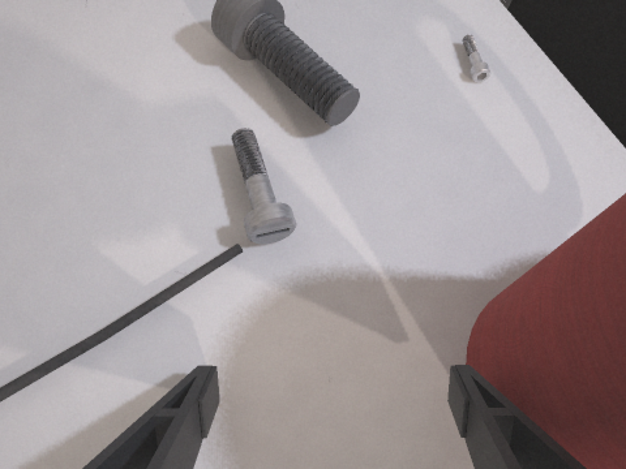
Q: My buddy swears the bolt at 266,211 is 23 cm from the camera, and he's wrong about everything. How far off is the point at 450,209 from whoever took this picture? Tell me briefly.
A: The point at 450,209 is at a depth of 21 cm.
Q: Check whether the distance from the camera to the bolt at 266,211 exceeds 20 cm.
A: no
